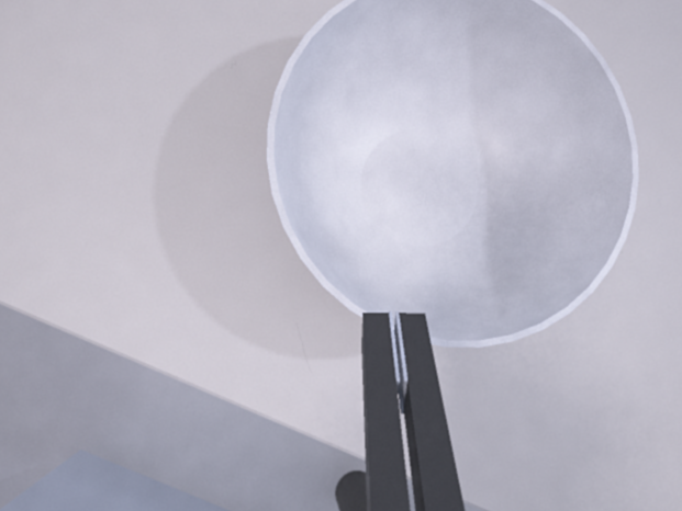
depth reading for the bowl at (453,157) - 11.6 inches.
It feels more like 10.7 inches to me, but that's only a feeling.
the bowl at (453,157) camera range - 11.6 inches.
